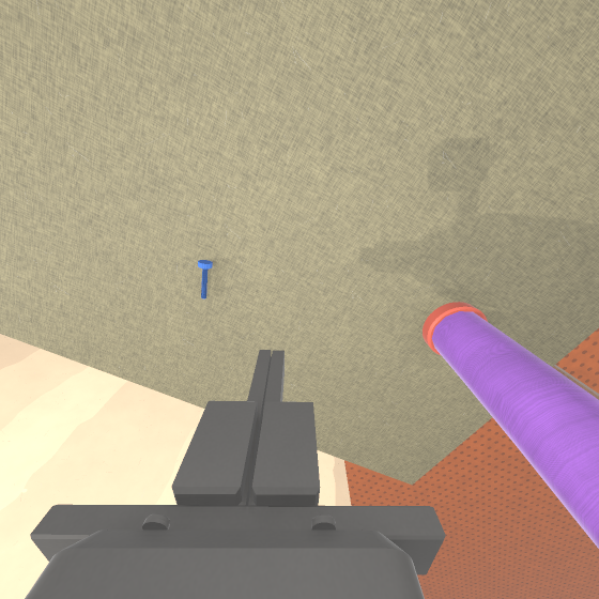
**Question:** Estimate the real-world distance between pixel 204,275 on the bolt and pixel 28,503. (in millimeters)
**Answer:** 540 mm

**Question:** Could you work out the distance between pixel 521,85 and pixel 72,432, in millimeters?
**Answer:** 969 mm

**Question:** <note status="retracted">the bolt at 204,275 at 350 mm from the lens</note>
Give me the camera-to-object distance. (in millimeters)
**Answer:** 344 mm

